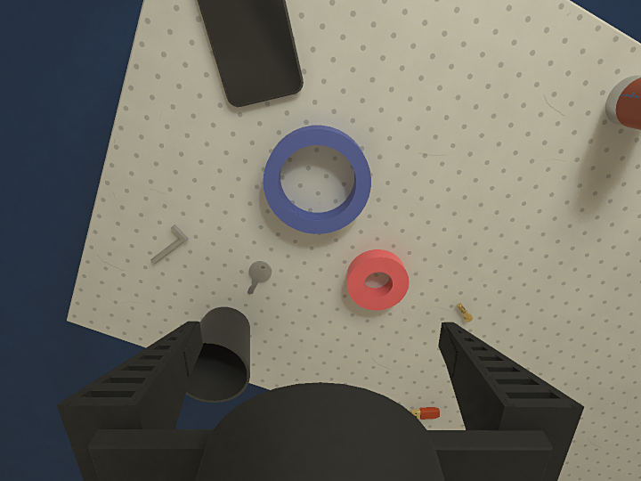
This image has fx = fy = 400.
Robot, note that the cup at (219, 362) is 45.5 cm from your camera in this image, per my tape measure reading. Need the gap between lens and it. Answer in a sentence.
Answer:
It's 45.5 cm away.
